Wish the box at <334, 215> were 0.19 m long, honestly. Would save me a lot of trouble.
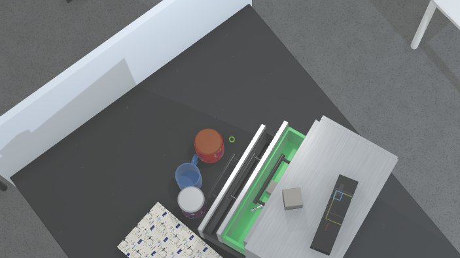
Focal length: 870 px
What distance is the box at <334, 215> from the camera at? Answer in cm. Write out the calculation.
Actual size ≈ 18.4 cm
Endpoints: (319, 251), (349, 178)
Size in the image = √((349 - 319)² + (251 - 178)²) = 79 px
Distance from the camera = focal length · actual size / size in the image = 870 · 18.4 / 79 = 202.6 cm
